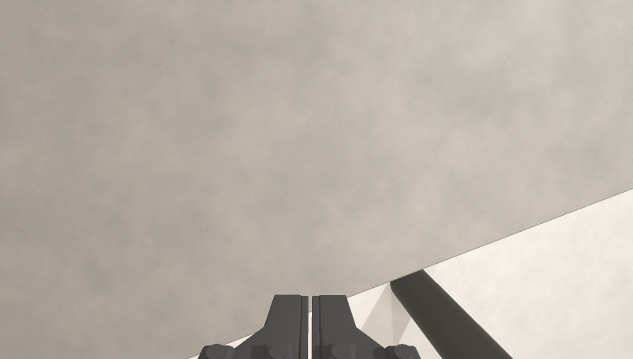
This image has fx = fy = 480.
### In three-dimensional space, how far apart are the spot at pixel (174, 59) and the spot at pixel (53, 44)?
My estimate is 0.086 m.

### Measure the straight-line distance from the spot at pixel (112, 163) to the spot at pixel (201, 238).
My estimate is 0.092 m.

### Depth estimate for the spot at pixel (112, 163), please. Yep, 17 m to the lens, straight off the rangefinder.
I think there's been a mix-up: it looks like 0.374 m, not 17 m.

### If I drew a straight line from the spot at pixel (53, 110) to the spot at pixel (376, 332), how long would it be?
Close to 0.939 m.

